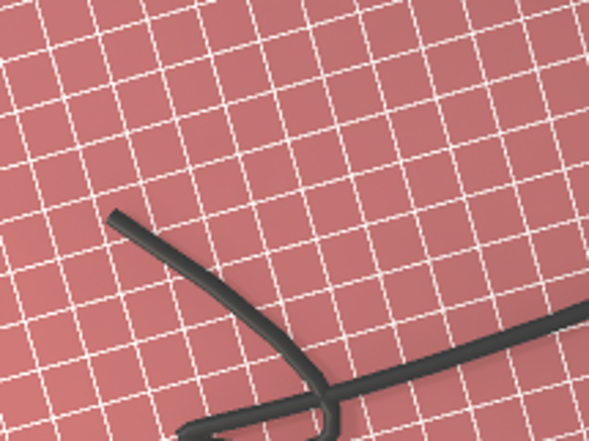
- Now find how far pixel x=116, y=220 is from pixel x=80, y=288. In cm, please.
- Approximately 3 centimetres
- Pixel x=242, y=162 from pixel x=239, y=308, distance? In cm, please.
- Approximately 5.1 centimetres
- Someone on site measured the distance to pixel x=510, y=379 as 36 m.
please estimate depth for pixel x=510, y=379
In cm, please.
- 36 m can't be right. It looks like about 35.8 centimetres.
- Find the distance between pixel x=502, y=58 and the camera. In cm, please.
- Approximately 35.3 centimetres
